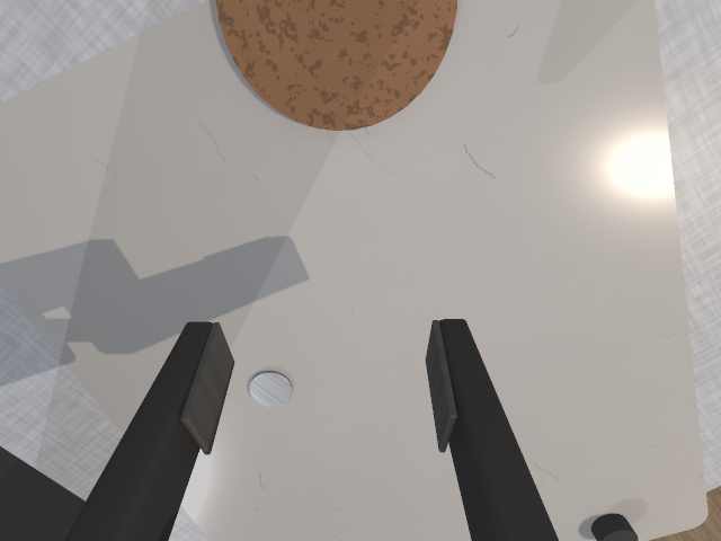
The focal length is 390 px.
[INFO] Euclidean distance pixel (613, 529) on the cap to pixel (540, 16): 30.3 centimetres
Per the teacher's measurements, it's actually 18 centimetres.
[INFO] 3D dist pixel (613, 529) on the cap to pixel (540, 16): 18 centimetres
